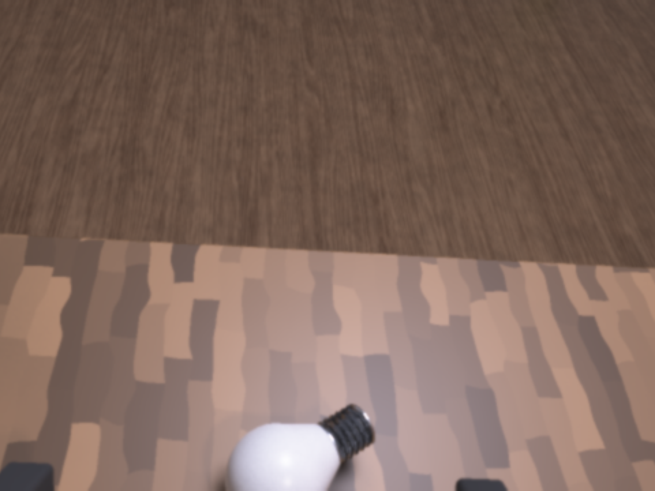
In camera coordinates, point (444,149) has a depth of 174.3cm.
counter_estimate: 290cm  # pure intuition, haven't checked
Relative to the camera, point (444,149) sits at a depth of 174.3cm.
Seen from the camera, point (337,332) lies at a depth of 21.6cm.
